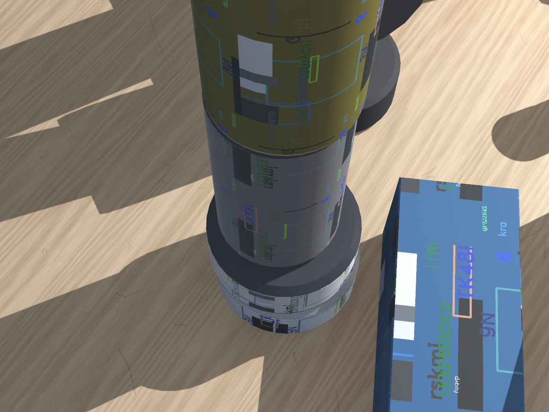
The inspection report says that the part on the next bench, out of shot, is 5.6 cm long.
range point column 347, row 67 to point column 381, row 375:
21.5 cm
